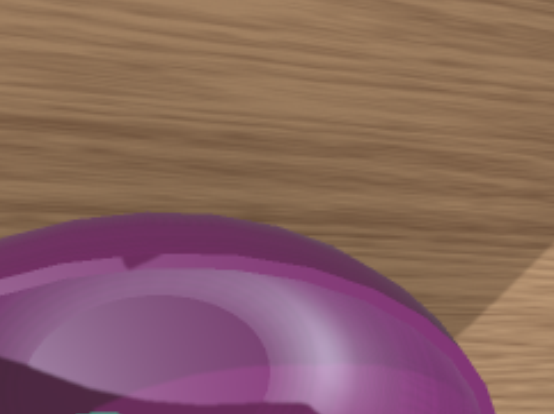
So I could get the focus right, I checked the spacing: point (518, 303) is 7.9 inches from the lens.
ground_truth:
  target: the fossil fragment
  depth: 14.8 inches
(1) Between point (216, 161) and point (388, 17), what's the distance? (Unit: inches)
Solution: about 1.7 inches
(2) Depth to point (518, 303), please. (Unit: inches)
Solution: 7.9 inches
